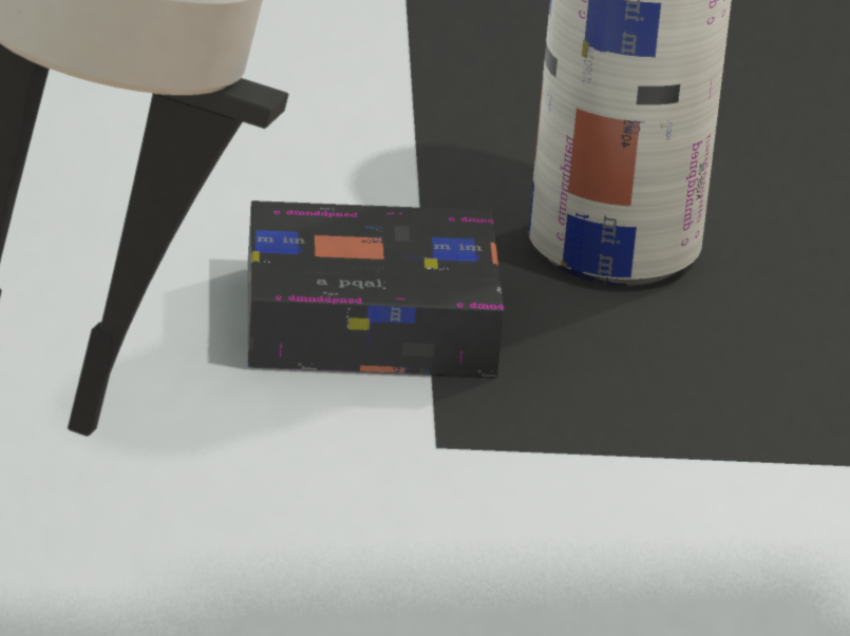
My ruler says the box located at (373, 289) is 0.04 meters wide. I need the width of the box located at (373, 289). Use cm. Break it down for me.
Physical size ~ 4.0 cm, as given
There's nothing to calculate: the width is 4.0 cm.
